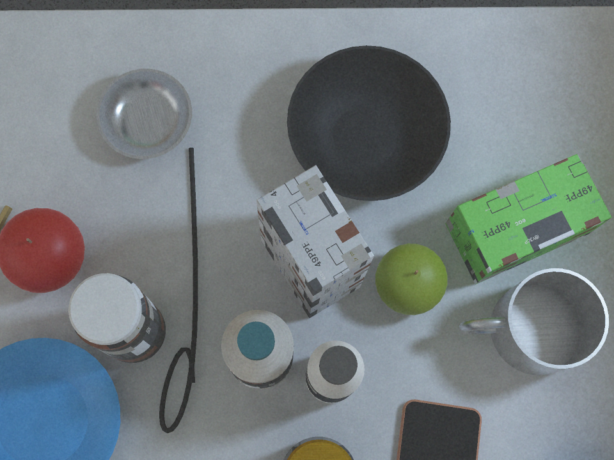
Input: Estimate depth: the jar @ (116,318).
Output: ~29.3 inches
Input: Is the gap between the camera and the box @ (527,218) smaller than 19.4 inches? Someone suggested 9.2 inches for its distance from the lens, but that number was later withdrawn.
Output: no
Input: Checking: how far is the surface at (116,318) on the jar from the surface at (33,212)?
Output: ~6.8 inches
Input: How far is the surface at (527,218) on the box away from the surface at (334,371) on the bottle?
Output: ~9.3 inches
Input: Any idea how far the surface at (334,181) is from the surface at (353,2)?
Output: ~39.1 inches
